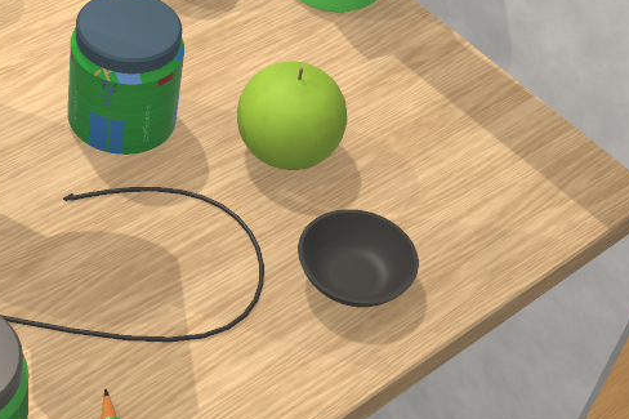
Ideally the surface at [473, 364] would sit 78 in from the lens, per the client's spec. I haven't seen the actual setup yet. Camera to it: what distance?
Around 58.3 in
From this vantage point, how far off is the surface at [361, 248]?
Around 40.9 in
